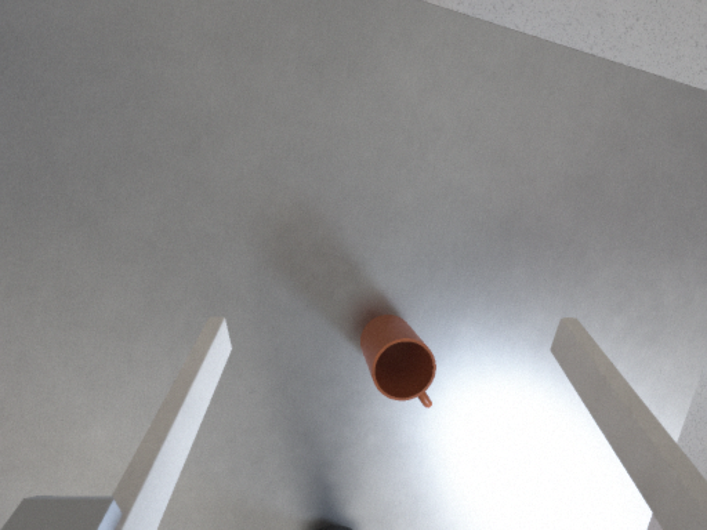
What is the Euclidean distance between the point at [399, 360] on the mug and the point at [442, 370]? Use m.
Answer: 0.059 m
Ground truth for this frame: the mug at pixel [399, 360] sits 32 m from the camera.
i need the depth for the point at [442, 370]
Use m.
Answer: 0.476 m
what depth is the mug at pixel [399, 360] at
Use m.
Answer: 32 m can't be right. It looks like about 0.463 m.
